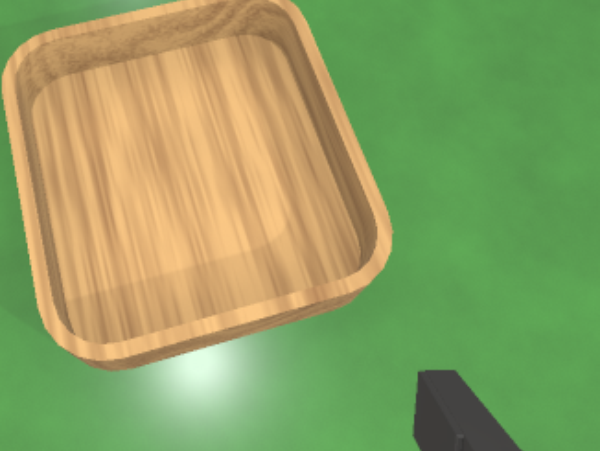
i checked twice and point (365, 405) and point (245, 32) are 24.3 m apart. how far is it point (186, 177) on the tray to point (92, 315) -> Straight line: 9.8 centimetres.
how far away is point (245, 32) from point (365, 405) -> It looks closer to 24.3 centimetres, so I'd double-check that 24.3 m.
